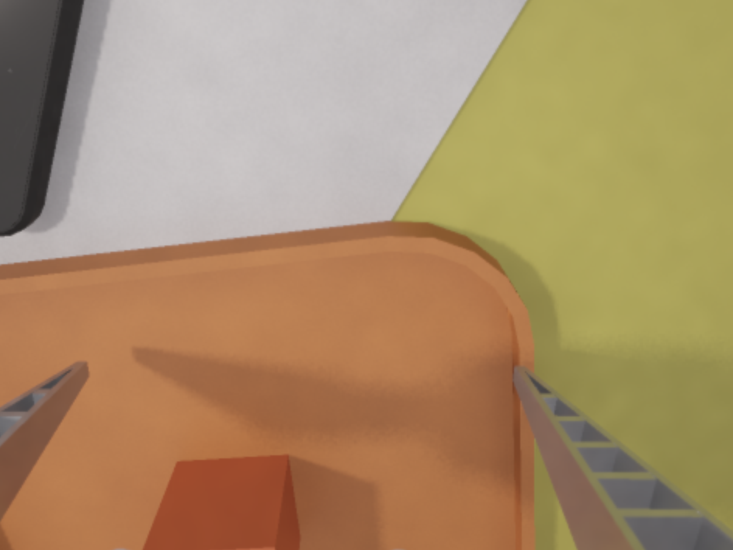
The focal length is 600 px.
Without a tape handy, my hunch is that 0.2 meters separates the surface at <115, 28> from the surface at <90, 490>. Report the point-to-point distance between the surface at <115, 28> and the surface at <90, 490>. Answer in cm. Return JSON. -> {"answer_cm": 12.6}
